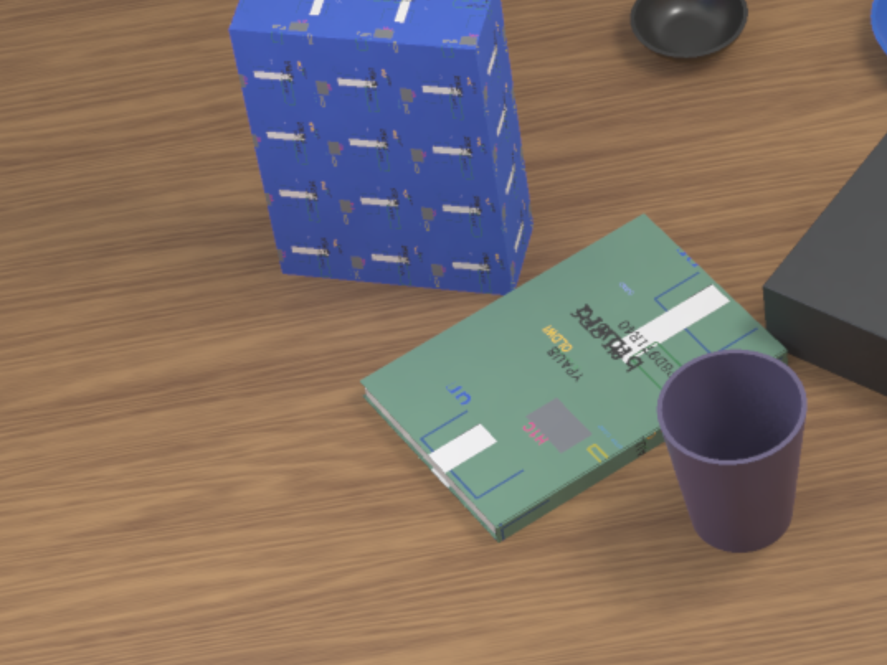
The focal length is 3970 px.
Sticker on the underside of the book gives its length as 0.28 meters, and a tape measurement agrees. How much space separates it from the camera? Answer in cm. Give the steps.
Physical span ≈ 28.0 cm, as given
Opposite edges: (426, 463), (718, 285)
Span in the image = √((718 - 426)² + (463 - 285)²) = 342 px
Depth = focal length × physical span / span in the image = 3970 × 28.0 / 342 = 325.0 cm
